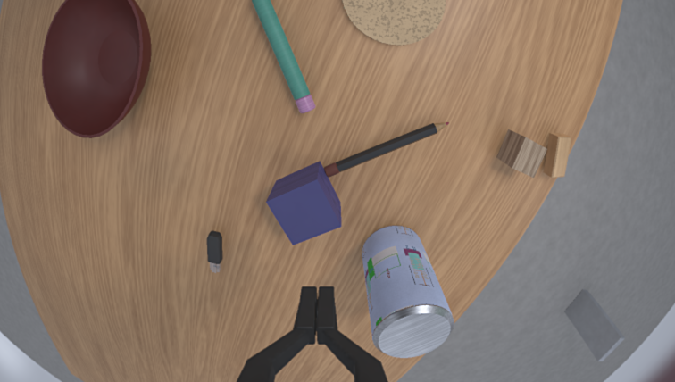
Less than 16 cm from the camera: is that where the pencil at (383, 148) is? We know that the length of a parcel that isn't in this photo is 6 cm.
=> no
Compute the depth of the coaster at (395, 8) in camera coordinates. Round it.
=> 21 cm
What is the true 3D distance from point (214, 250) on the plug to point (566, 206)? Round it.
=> 136 cm
